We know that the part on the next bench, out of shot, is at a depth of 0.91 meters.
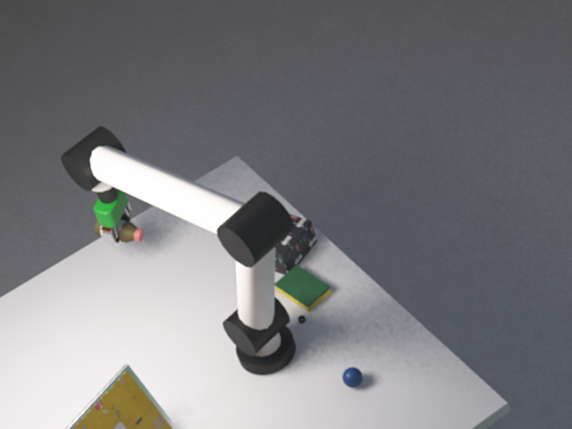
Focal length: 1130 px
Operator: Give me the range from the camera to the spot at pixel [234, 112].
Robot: 4.38 meters
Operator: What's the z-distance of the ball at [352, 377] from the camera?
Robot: 2.34 meters
